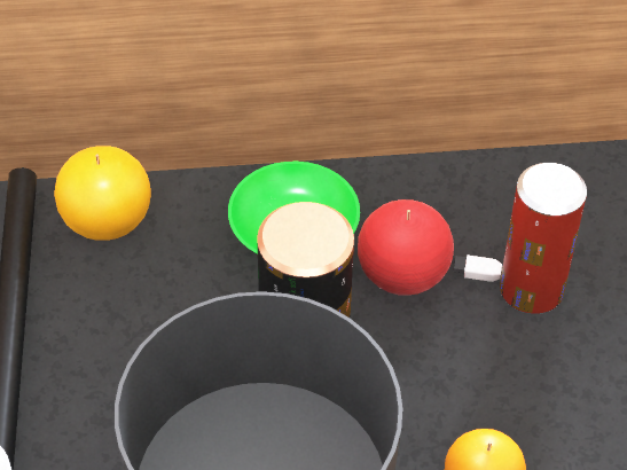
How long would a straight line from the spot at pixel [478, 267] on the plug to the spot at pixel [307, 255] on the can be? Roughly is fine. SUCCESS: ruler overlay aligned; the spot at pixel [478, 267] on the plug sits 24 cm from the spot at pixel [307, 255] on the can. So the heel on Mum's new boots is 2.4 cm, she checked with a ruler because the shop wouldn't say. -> 24 cm
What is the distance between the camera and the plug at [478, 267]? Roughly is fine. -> 164 cm.
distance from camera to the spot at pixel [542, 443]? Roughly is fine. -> That's 152 cm.
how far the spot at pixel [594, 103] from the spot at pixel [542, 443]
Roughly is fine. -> Straight line: 90 cm.
